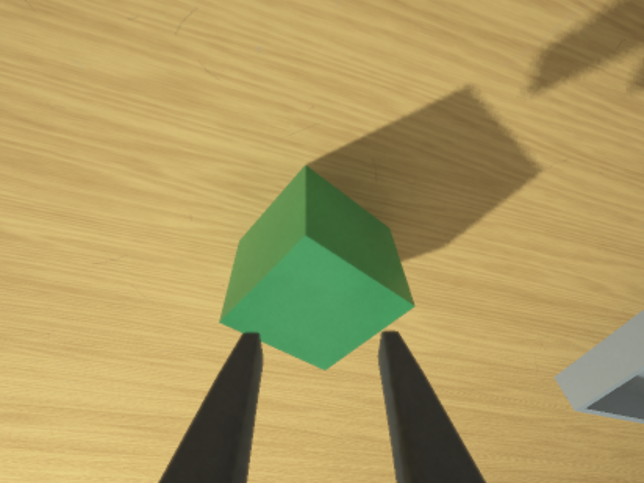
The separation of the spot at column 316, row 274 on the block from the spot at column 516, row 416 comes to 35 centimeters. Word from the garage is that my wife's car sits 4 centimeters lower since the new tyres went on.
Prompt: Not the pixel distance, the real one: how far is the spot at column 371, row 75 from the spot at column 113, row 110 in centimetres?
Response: 12.4 cm

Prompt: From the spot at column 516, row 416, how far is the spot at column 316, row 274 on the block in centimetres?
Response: 35 cm

